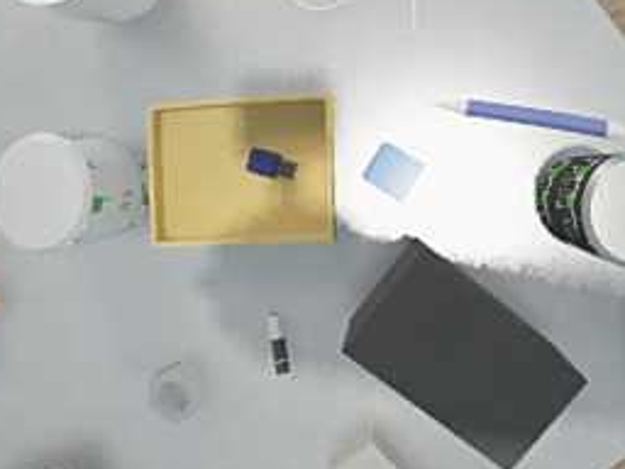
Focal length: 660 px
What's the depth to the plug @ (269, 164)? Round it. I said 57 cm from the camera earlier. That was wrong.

46 cm.

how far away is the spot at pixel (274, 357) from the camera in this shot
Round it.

47 cm.

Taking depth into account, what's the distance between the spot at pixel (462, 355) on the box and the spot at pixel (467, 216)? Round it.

12 cm.

